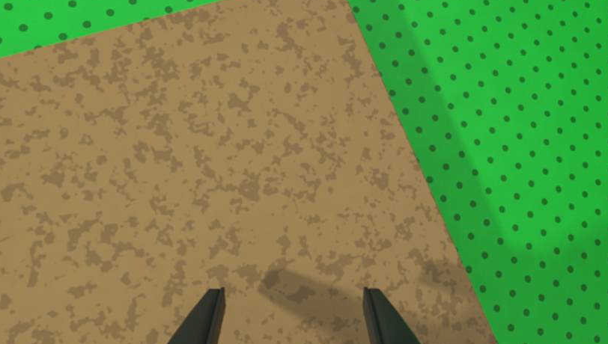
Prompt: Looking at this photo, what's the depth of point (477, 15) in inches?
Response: around 8 inches

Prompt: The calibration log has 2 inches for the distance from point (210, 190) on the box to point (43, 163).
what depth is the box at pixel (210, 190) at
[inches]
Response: around 5 inches

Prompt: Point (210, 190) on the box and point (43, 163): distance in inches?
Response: 2 inches

